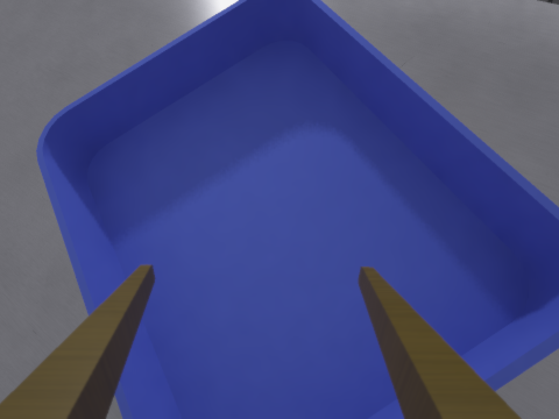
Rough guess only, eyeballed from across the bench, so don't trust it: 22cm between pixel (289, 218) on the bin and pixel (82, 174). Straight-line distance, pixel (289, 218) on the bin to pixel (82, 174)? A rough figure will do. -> 20cm.
